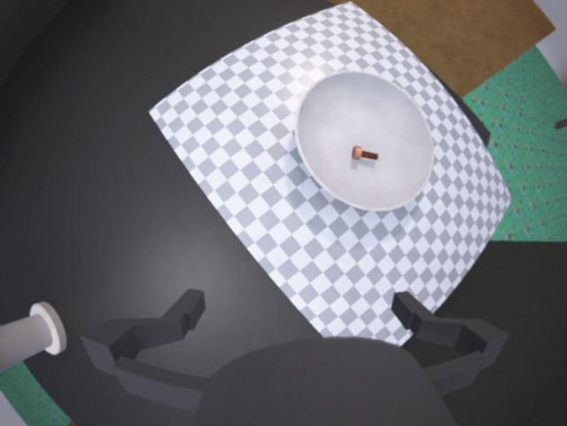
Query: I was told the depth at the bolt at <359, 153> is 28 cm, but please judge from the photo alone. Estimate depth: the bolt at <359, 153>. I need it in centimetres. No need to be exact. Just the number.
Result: 24
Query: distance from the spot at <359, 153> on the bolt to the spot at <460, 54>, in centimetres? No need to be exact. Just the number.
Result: 55
